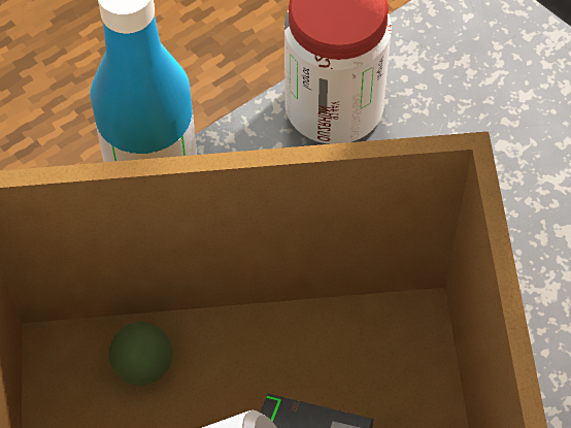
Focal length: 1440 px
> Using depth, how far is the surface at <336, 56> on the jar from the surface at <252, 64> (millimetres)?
1194
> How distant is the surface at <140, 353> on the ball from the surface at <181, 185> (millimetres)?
130
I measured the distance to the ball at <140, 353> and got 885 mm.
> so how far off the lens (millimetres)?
885
